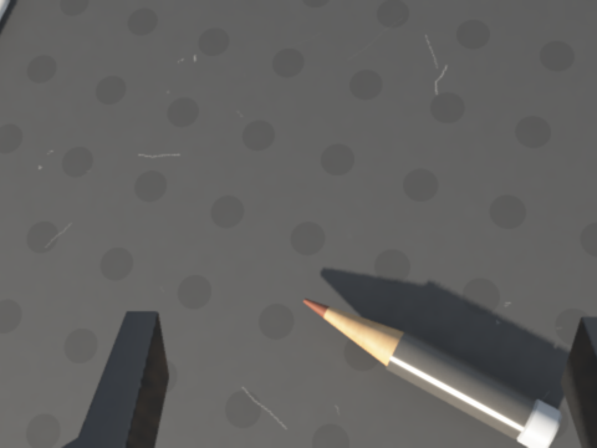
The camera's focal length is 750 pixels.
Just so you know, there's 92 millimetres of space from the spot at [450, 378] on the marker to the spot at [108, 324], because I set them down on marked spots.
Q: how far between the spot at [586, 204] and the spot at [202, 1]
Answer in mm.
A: I get 127 millimetres.
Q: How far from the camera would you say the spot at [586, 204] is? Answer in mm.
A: The depth is 199 millimetres.
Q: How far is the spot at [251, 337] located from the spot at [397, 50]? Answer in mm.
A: I get 92 millimetres.
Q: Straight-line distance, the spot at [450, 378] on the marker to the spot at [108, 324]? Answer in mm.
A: Straight line: 92 millimetres.
